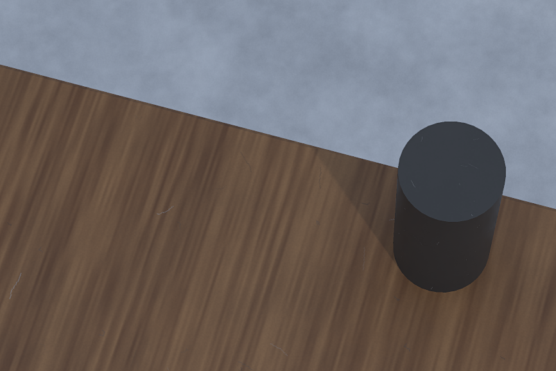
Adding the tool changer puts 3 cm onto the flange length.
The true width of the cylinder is 4 cm.
